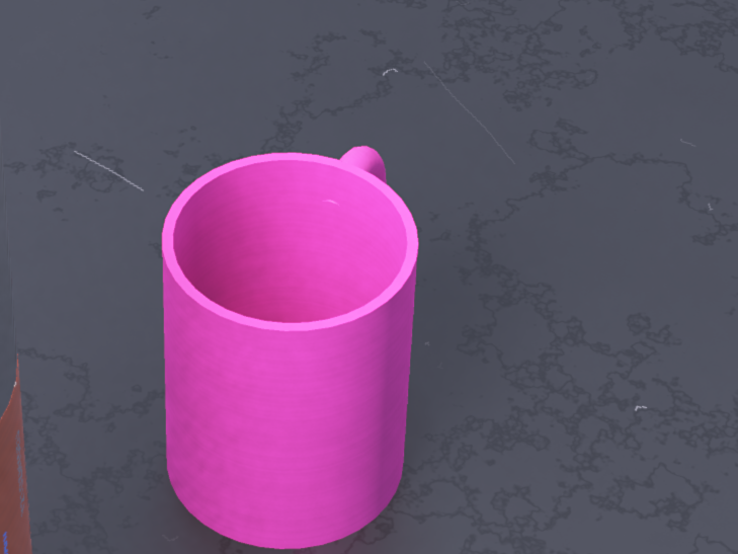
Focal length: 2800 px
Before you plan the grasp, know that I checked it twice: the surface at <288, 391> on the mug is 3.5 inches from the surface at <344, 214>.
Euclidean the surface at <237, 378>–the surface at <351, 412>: 1.9 inches
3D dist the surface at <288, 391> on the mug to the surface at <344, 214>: 3.5 inches
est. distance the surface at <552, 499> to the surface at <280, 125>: 9.8 inches
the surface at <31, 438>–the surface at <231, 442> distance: 4.4 inches
